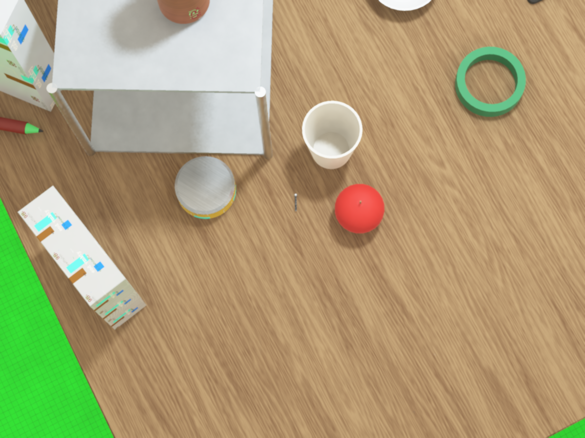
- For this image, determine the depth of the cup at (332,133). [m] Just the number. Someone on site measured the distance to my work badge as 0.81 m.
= 1.83
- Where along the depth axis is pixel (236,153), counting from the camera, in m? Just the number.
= 1.82
